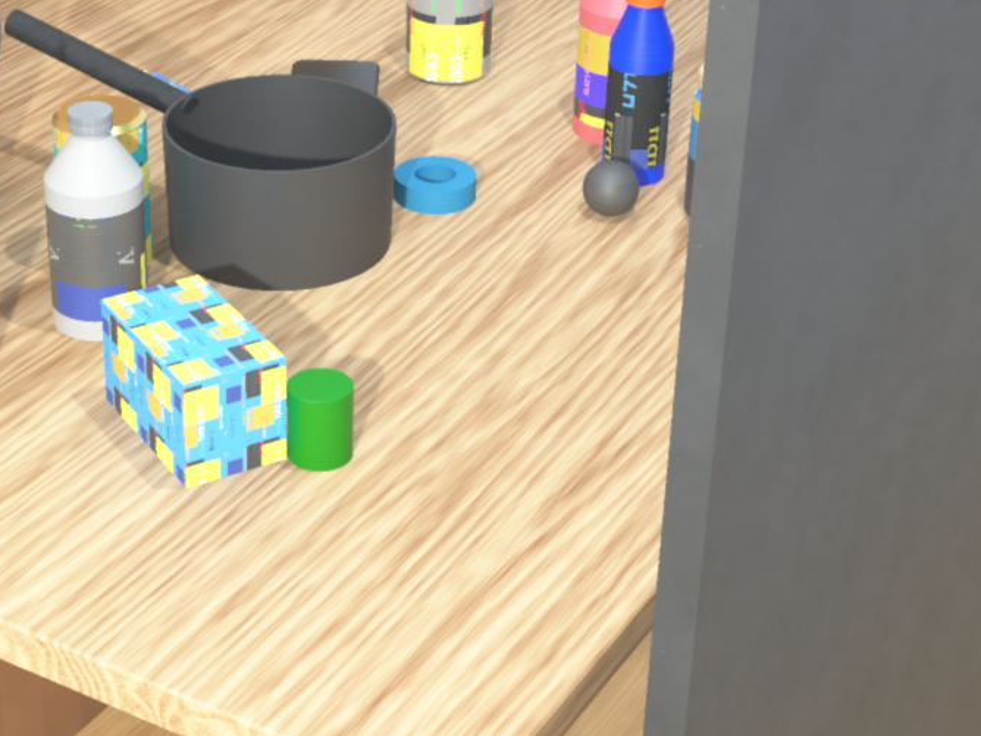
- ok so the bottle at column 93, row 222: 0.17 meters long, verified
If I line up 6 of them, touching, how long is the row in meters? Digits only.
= 1.02
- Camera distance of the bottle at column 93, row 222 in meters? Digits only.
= 1.56
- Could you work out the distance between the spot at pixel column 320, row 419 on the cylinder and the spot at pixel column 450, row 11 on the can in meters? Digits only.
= 0.62
